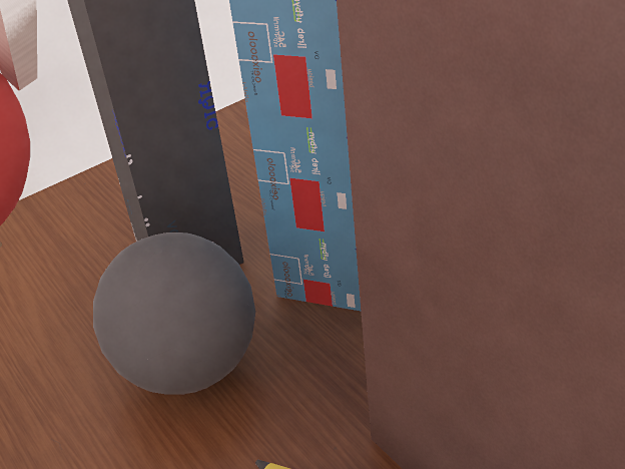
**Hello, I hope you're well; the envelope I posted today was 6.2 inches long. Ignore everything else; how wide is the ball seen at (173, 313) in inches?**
Approximately 2.5 inches

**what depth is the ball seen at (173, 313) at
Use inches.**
Approximately 13.8 inches

